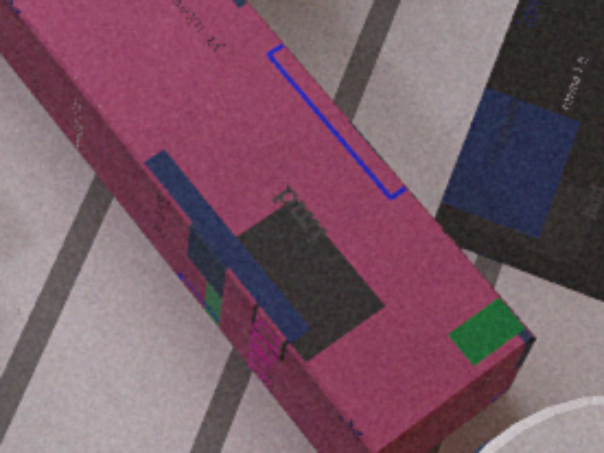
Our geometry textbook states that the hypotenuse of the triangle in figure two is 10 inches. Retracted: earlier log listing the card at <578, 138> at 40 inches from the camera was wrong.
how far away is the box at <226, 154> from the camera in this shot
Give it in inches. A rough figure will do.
17
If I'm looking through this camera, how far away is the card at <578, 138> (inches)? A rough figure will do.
19
